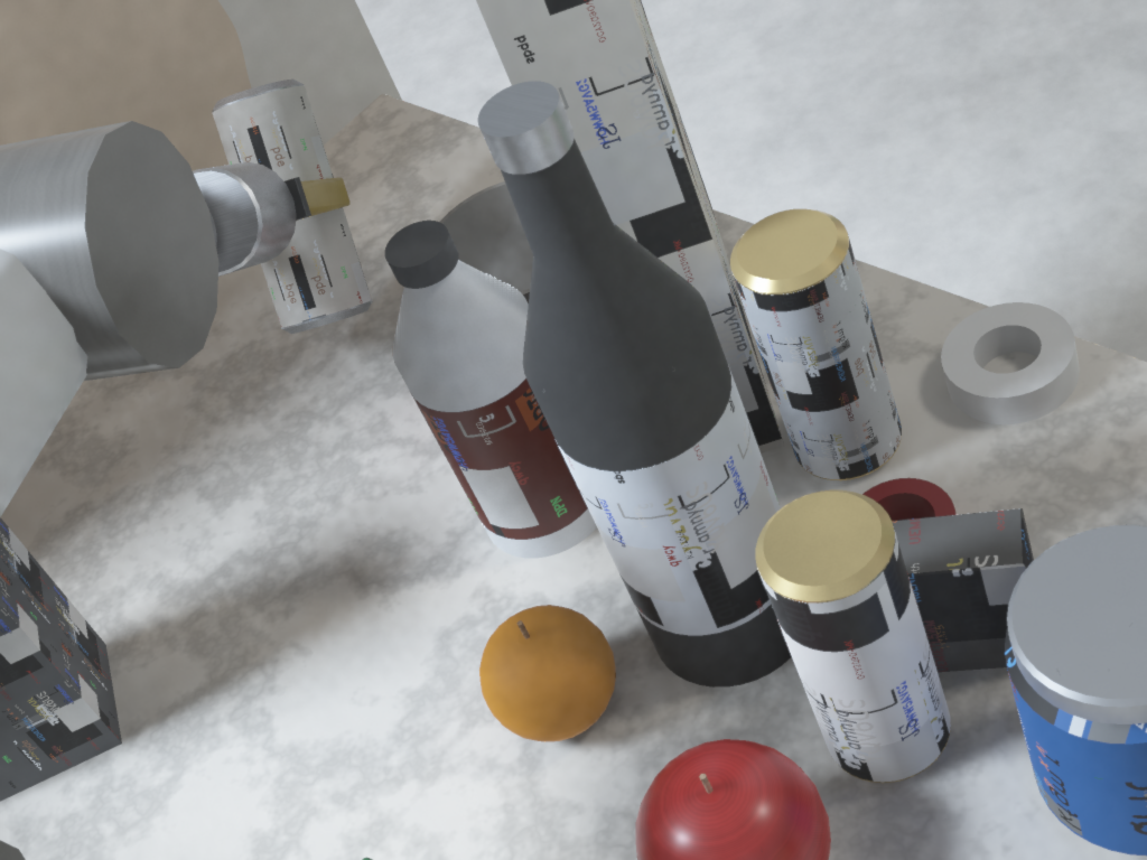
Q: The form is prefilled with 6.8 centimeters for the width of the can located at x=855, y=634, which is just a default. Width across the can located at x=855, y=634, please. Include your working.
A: Depth ~ 70.8 cm
Edges: (792, 658), (919, 615)
Apparent span = sqrt((919 - 792)**2 + (658 - 615)**2) = 134 px
Focal length ~ 1840 px
Actual span = depth * apparent span / focal length = 70.8 * 134 / 1840 = 5.2 cm
